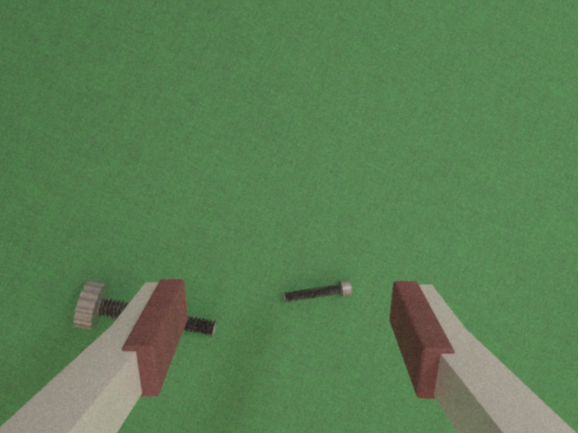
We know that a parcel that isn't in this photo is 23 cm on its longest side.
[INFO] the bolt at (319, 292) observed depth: 24 cm.
